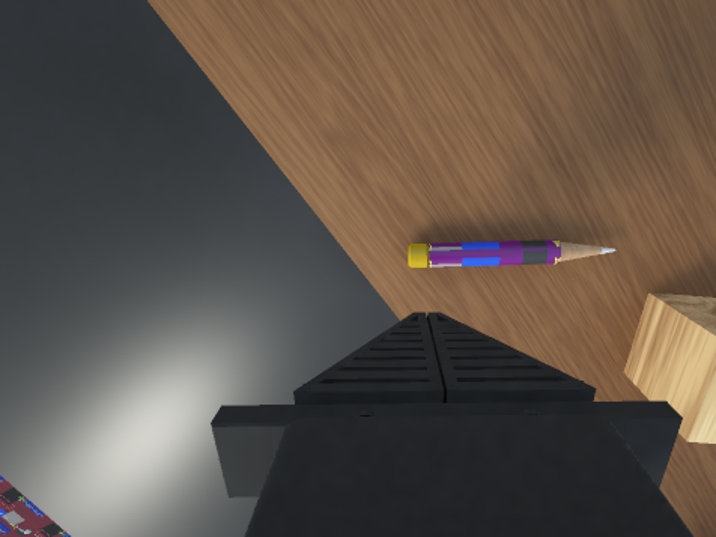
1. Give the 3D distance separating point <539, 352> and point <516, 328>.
1.7 cm
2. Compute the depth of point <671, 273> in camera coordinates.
14.1 cm
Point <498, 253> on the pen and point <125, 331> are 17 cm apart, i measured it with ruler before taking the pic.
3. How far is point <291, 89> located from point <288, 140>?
1.8 cm
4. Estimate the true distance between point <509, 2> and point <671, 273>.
12.3 cm
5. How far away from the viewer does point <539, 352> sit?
15.6 cm
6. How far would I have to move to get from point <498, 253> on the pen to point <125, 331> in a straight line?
17 cm
